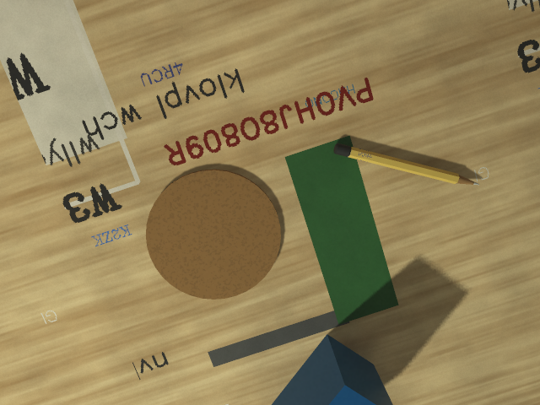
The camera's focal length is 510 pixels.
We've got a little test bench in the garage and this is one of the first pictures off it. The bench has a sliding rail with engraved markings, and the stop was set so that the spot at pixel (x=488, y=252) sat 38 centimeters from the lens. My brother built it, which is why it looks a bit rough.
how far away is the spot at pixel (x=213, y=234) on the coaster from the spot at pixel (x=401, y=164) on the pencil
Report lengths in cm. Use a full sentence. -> From the spot at pixel (x=401, y=164) on the pencil to the spot at pixel (x=213, y=234) on the coaster it is 14.1 cm.
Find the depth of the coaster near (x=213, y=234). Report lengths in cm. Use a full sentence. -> The depth of the coaster near (x=213, y=234) is 36.1 cm.
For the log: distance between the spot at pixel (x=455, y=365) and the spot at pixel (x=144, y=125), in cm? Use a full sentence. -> A straight line from the spot at pixel (x=455, y=365) to the spot at pixel (x=144, y=125) would be 29.9 cm long.
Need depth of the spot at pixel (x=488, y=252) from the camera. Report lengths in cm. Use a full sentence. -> The scene depth at the spot at pixel (x=488, y=252) is 38 cm.
